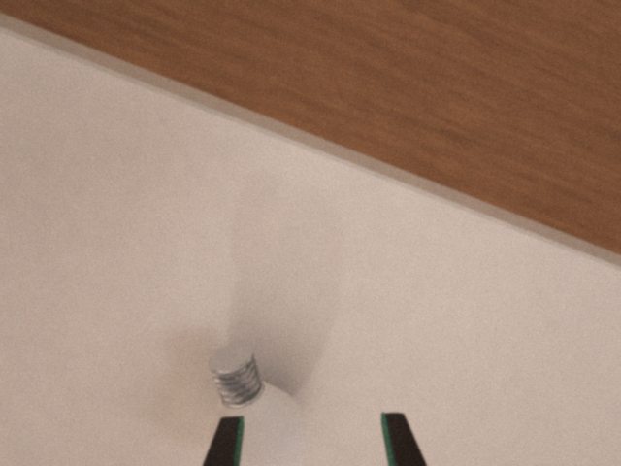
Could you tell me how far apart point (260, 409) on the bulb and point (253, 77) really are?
~0.734 m

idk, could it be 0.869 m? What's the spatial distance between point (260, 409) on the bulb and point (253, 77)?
~0.734 m

